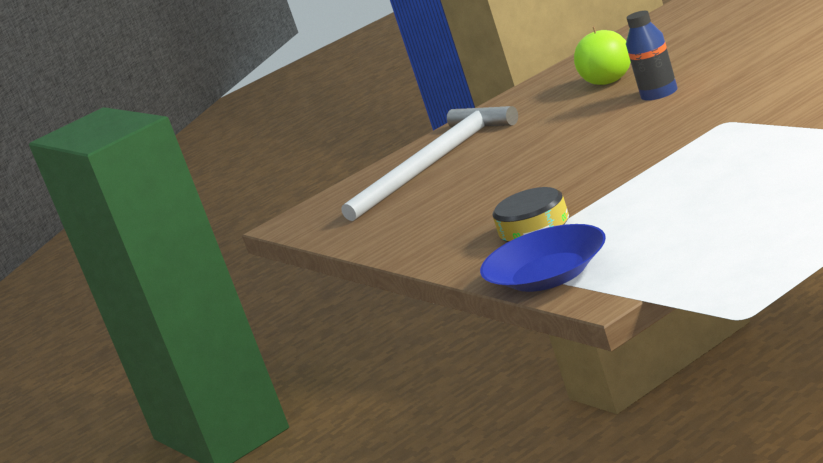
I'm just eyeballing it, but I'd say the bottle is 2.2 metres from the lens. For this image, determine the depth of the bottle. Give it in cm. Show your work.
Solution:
Physical span ≈ 12.0 cm
Endpoints: (636, 11), (660, 98)
Span in the image = √((660 - 636)² + (98 - 11)²) = 90 px
Focal length ≈ 1690 px
Depth = focal length · physical span / span in the image = 1690 · 12.0 / 90 = 225.3 cm
